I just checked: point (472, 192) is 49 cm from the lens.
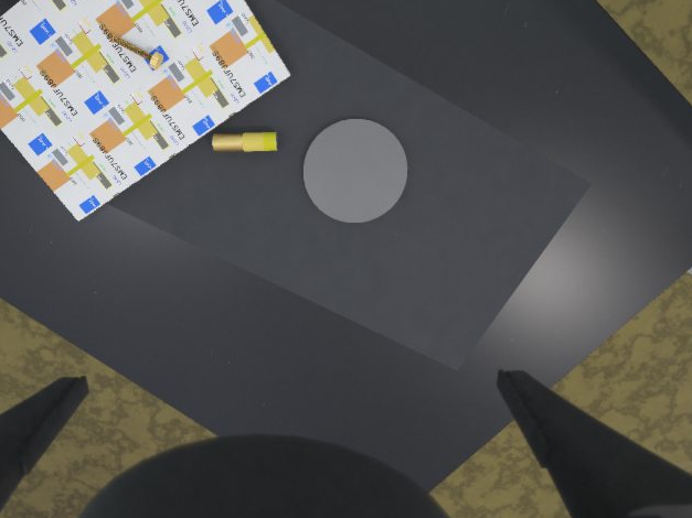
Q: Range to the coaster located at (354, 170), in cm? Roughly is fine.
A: 47
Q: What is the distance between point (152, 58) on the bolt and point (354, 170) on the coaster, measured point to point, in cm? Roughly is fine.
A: 20
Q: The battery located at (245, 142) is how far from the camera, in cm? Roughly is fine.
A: 45
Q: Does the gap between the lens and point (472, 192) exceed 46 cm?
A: yes
